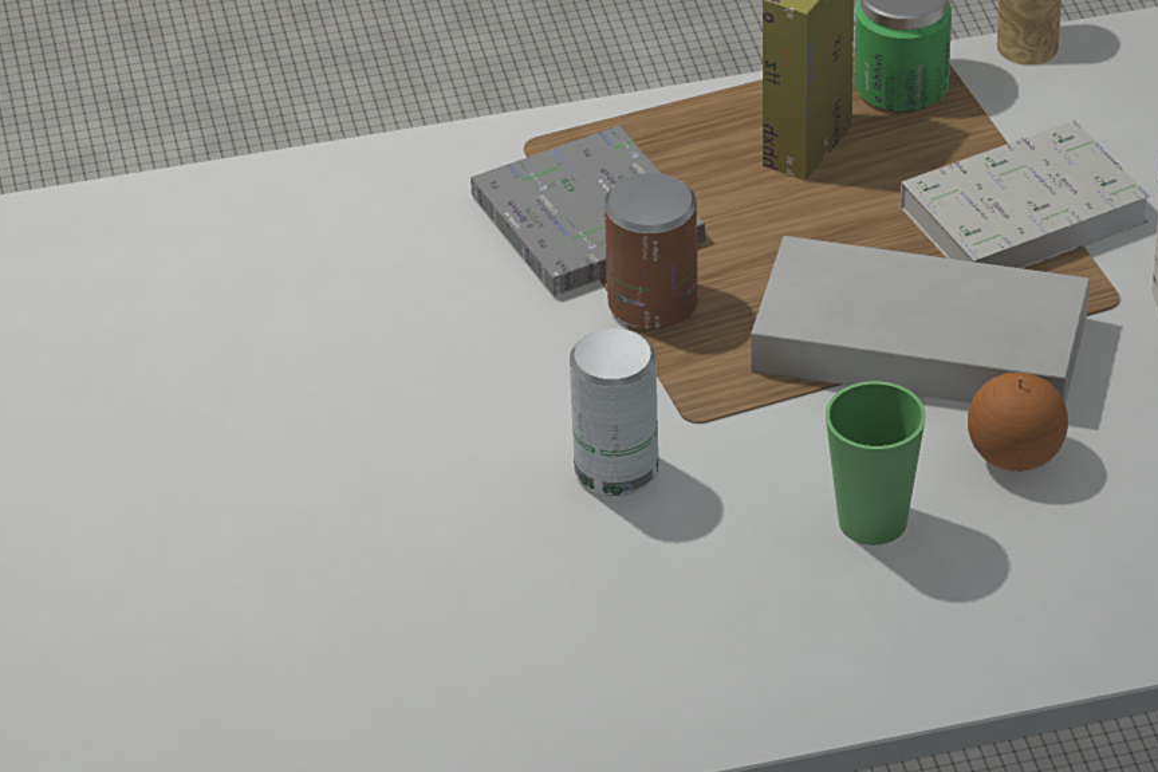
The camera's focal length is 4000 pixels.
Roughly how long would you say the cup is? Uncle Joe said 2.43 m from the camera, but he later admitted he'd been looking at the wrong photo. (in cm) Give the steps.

Distance from the camera: about 305.5 cm
Endpoints: (875, 382), (875, 544)
Size in pixels = 544 - 382 = 162 px
Real size = distance from the camera * size in pixels / focal length = 305.5 * 162 / 4000 = 12.4 cm
